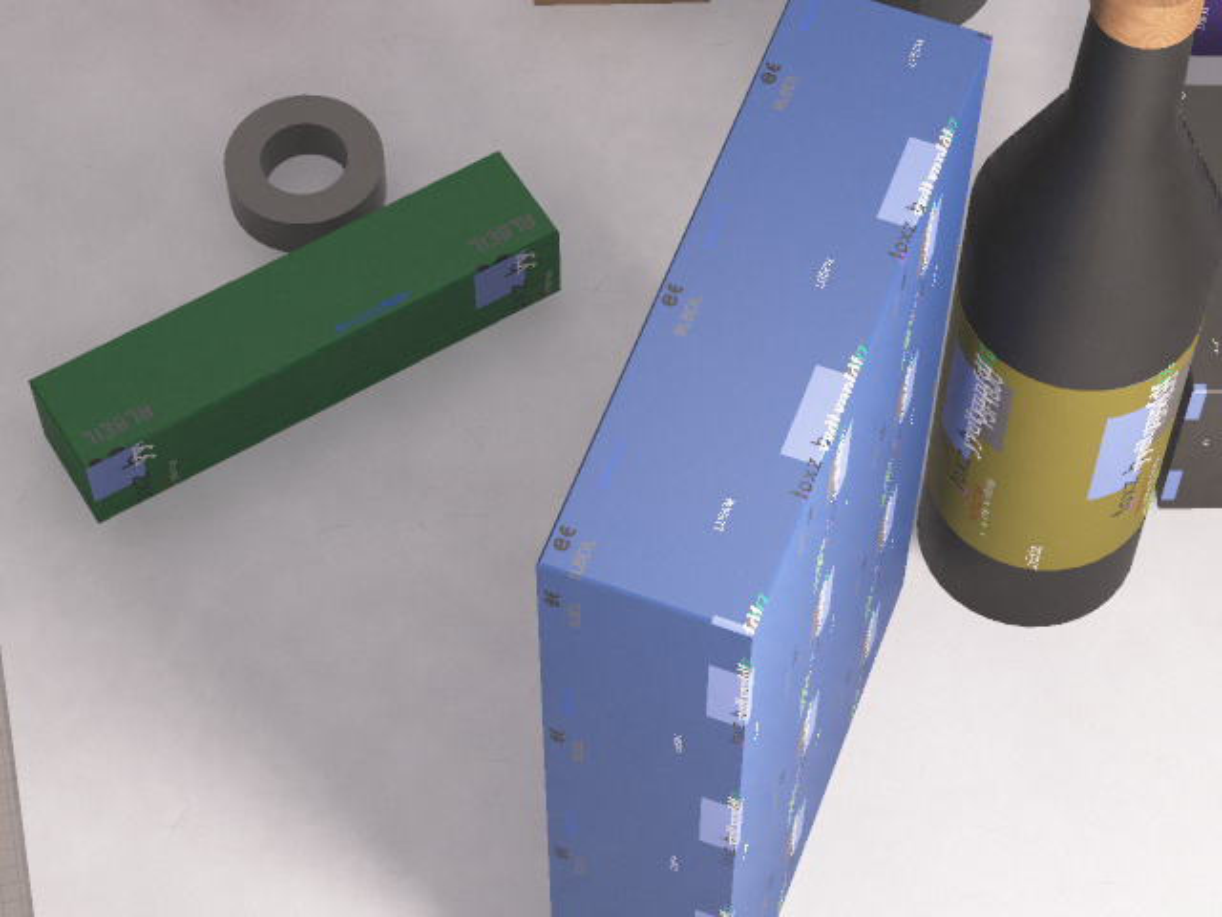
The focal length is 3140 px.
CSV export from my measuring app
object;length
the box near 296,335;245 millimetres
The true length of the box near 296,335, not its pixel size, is 245 millimetres.
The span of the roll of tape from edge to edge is 78 millimetres.
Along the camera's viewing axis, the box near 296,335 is 1400 millimetres out.
